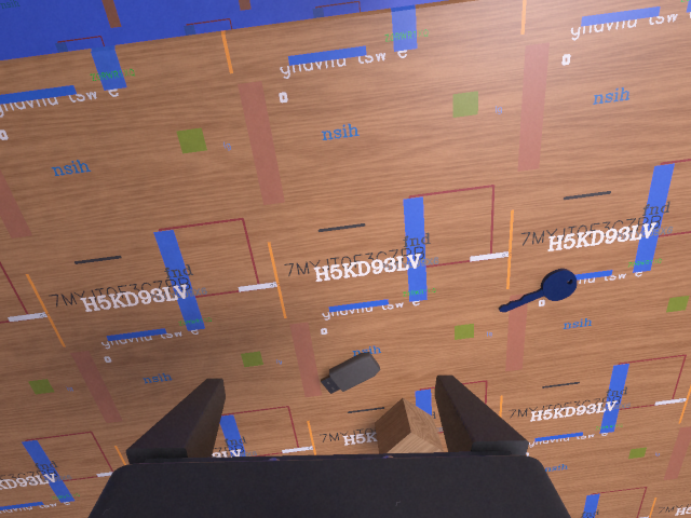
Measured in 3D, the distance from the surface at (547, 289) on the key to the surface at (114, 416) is 326 mm.
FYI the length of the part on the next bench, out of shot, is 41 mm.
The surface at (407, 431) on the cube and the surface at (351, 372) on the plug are 56 mm apart.
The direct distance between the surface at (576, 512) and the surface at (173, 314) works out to 405 mm.
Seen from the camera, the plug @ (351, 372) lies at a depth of 284 mm.
